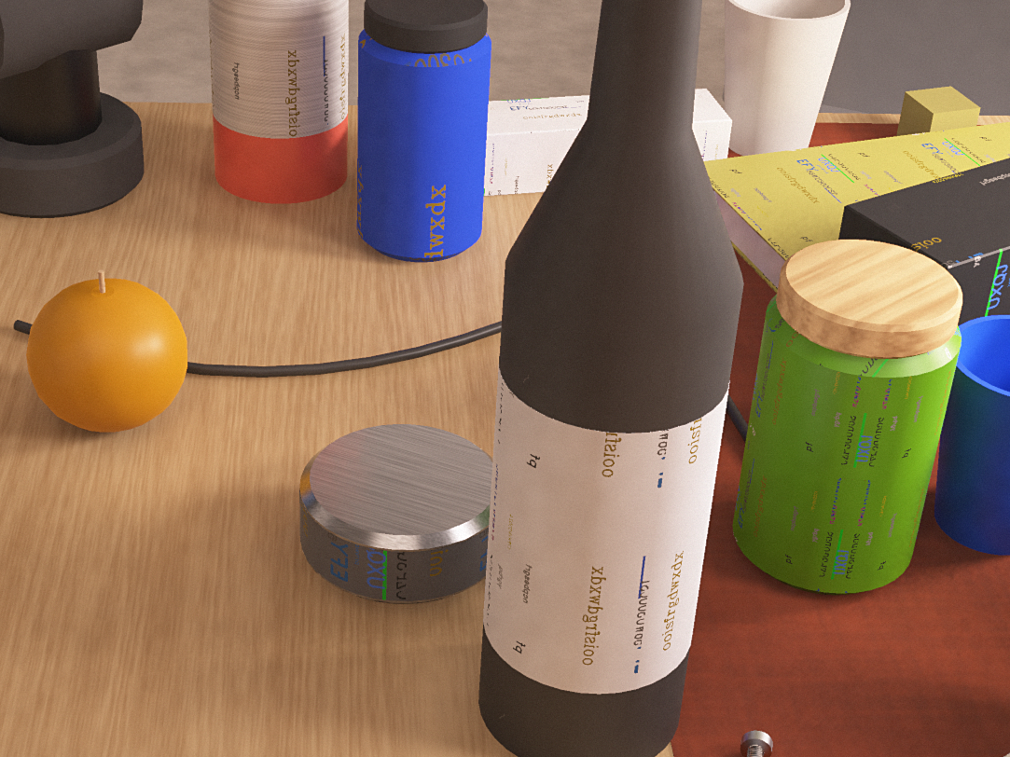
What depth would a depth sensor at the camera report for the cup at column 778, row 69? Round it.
Estimated at 103 centimetres.
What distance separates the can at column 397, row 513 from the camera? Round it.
71 centimetres or so.
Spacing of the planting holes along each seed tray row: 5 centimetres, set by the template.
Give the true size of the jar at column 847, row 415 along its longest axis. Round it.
About 14 centimetres.
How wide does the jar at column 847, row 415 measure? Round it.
I'd say 7 centimetres.
